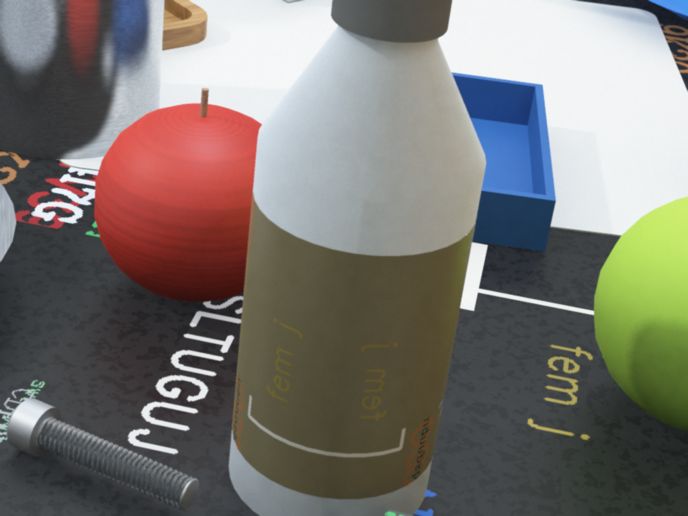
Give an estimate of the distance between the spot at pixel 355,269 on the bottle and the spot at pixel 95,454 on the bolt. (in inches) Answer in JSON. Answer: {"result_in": 4.1}
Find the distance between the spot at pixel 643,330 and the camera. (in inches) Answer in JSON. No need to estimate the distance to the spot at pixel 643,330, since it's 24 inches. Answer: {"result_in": 24}
